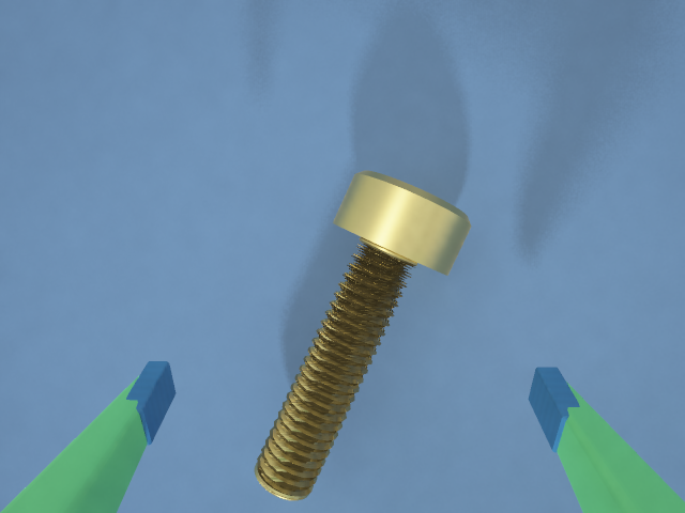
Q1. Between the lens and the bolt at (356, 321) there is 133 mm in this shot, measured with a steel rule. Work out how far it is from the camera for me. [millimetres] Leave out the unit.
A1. 133

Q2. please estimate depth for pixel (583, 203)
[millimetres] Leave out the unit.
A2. 135

